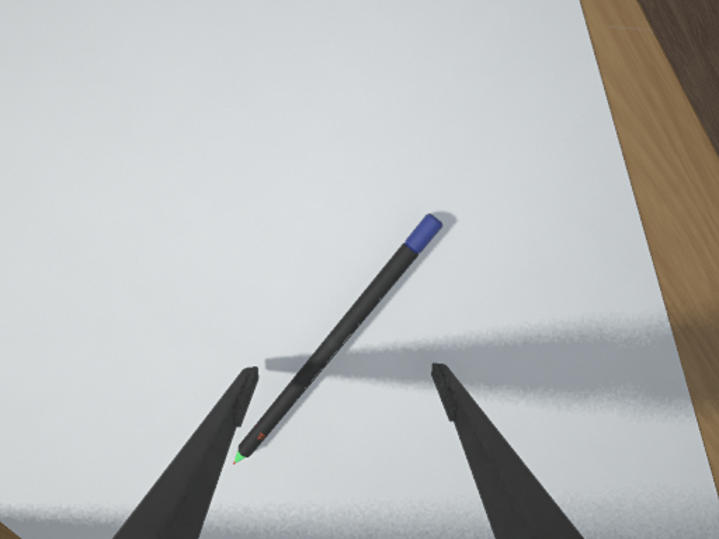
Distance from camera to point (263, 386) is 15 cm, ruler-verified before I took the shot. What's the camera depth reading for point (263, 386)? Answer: It's 15 cm.
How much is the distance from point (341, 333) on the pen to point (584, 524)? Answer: Straight line: 17 cm.
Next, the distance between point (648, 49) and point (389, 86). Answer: Straight line: 8 cm.
